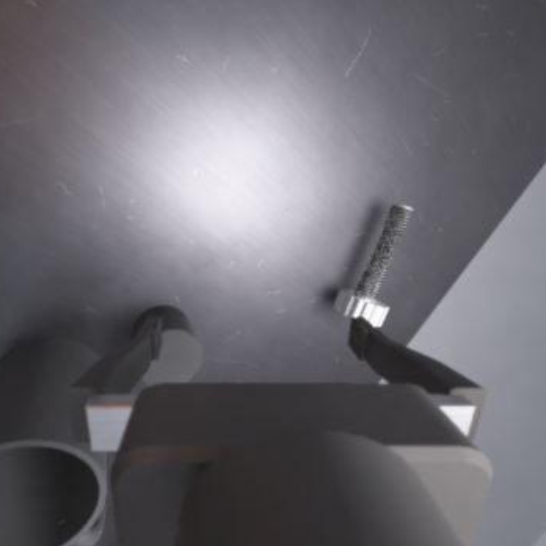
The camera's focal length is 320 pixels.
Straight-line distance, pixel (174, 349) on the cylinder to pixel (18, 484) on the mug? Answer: 4.3 in
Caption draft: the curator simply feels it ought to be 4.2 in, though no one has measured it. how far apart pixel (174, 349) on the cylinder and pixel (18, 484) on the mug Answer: 4.3 in
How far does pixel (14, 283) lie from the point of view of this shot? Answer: 6.3 in
